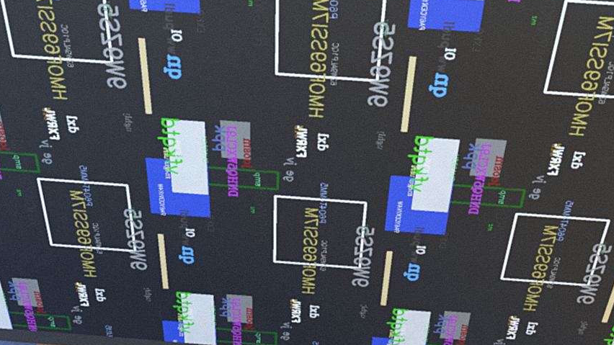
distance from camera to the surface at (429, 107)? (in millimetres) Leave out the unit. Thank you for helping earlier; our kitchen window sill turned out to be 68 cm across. 402
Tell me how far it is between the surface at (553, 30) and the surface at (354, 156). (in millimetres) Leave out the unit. 99
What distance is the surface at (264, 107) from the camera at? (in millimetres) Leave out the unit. 408
